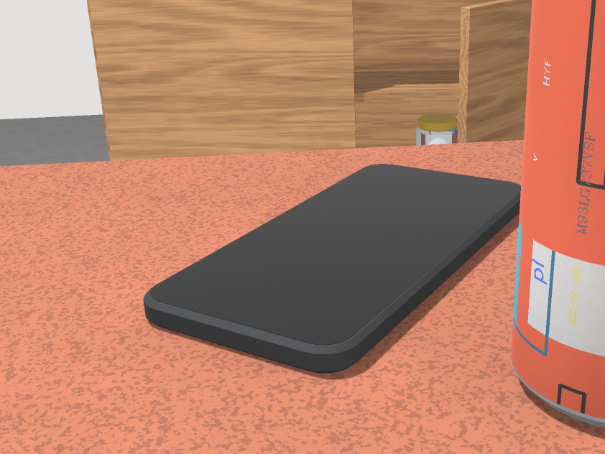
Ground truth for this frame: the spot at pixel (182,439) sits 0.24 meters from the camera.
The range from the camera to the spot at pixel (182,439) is 0.24 meters.
